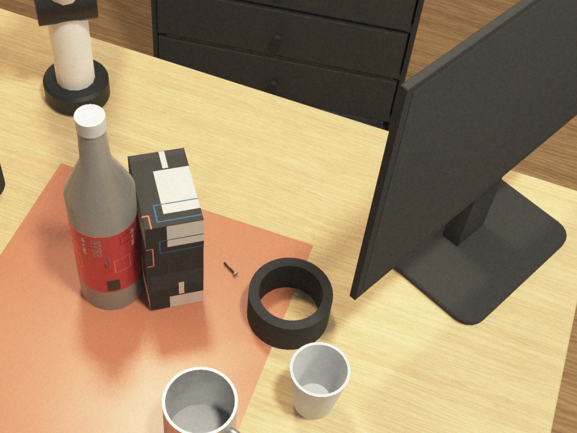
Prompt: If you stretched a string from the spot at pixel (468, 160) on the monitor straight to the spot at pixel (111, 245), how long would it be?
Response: approximately 39.4 cm

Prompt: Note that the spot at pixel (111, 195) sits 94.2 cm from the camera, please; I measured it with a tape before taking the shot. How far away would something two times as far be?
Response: 188.4 cm

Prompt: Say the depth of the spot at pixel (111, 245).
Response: approximately 99 cm

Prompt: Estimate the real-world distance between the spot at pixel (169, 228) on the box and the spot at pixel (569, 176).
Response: approximately 166.1 cm

